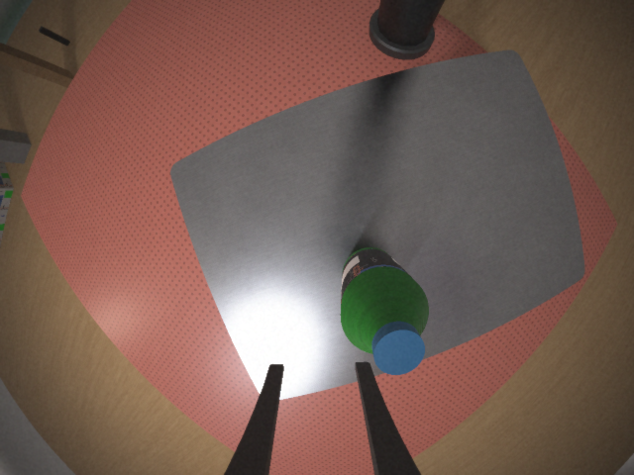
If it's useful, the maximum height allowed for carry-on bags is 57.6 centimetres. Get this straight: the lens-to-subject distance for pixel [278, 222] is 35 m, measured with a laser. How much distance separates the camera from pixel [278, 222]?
Roughly 35.2 centimetres. The 35 m figure must have the wrong number or unit.
